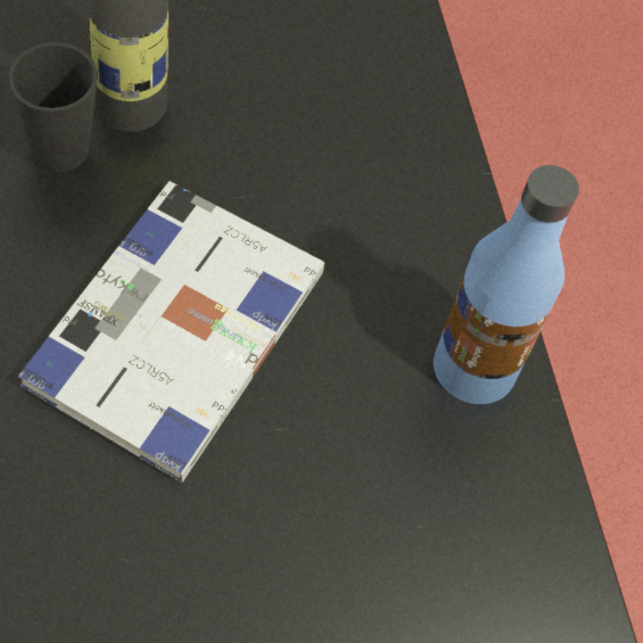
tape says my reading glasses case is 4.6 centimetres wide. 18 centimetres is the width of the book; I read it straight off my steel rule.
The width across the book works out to 18 centimetres.
